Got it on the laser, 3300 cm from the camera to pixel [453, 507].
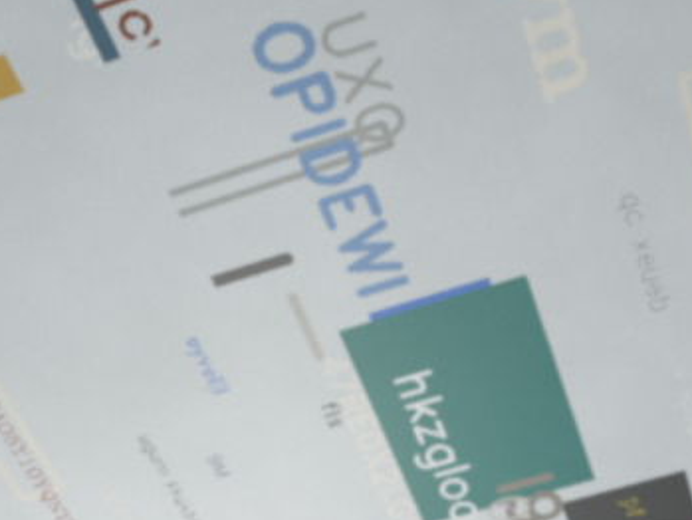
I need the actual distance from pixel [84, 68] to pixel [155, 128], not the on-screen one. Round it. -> 2 cm
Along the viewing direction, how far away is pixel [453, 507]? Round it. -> 3300 cm can't be right. It looks like about 26 cm.
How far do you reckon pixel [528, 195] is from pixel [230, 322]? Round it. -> 8 cm
